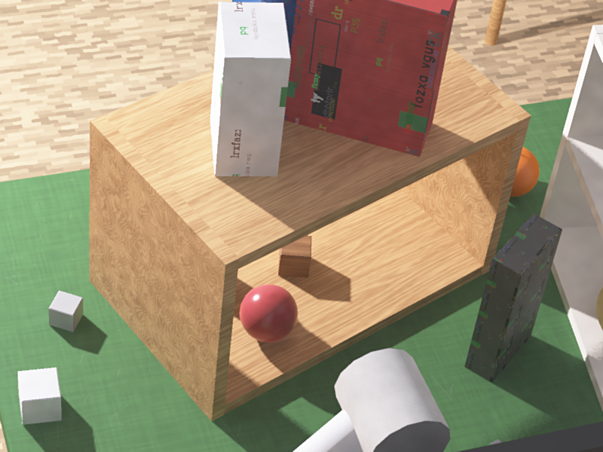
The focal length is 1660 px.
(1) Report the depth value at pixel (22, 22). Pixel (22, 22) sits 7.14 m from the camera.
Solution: 7.14 m
